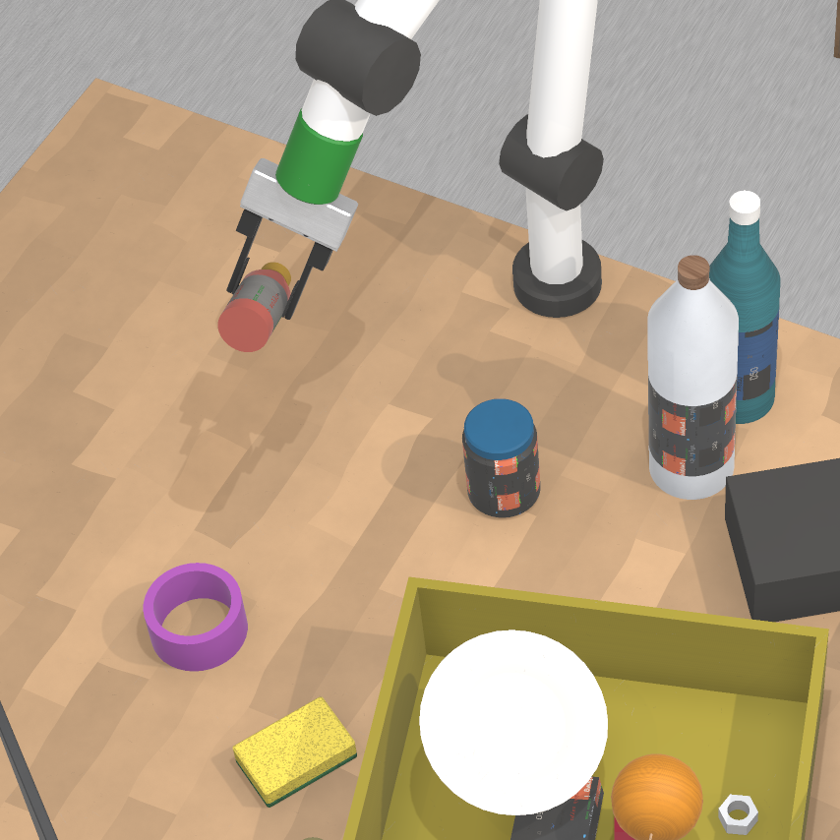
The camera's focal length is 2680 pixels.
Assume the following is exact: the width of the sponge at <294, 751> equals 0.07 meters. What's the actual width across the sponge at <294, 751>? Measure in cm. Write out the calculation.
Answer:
Actual size = 7.0 cm (given)
So the width is 7.0 cm.
